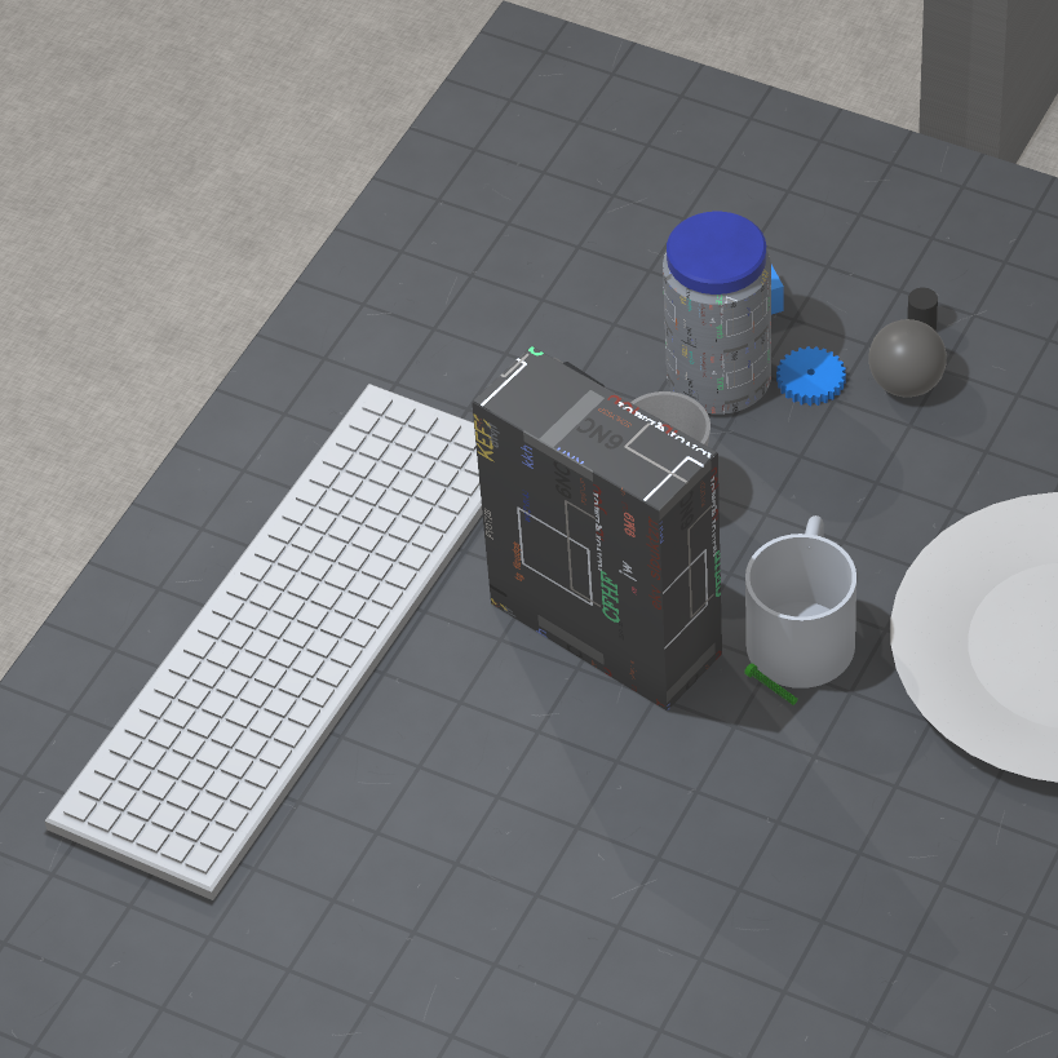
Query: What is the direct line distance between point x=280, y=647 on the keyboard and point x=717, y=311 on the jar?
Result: 39 cm
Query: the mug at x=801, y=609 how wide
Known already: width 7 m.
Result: Roughly 7 cm. The 7 m figure must have the wrong number or unit.
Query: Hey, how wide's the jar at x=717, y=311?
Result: 8 cm
